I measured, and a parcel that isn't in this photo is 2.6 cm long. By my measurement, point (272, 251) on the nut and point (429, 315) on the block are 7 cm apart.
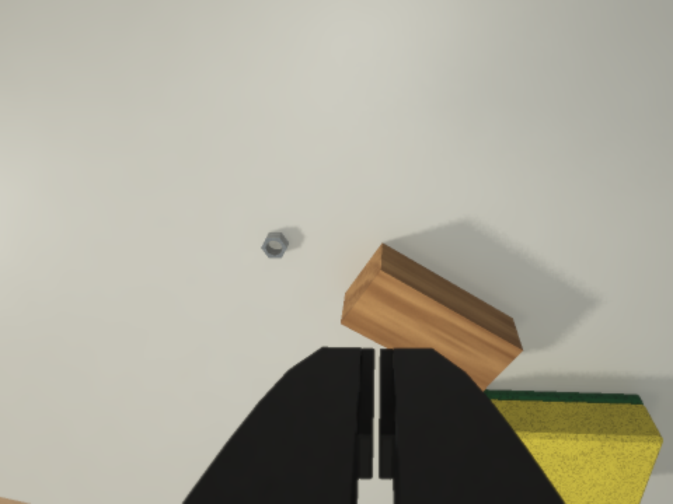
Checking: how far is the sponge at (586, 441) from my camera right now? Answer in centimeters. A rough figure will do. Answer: 23 cm
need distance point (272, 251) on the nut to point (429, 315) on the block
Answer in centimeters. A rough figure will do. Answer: 7 cm
